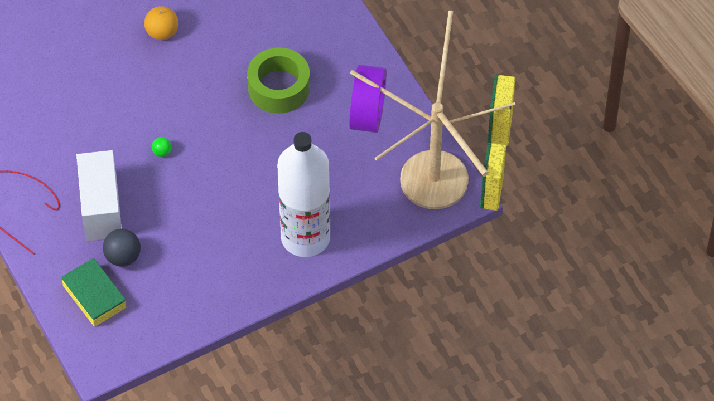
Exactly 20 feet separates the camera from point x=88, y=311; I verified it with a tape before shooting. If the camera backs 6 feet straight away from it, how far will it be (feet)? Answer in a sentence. That comes to 26 feet.
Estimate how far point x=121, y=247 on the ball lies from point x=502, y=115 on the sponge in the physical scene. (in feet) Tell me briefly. Straight line: 3.1 feet.
